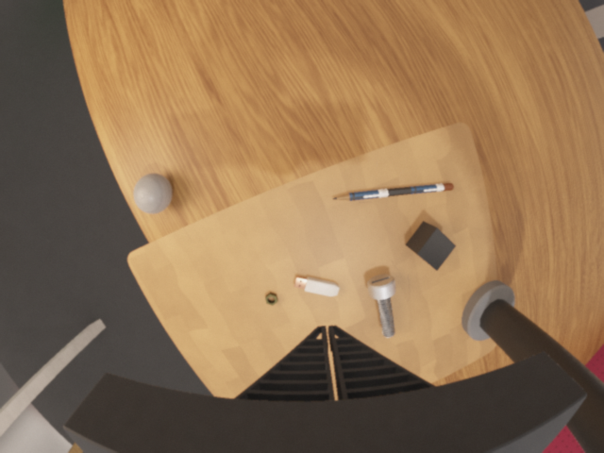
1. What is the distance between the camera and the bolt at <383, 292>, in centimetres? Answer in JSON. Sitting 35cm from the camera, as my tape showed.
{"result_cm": 35}
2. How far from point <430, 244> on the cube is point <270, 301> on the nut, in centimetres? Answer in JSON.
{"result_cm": 25}
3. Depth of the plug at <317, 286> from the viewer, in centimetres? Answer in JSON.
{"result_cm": 37.8}
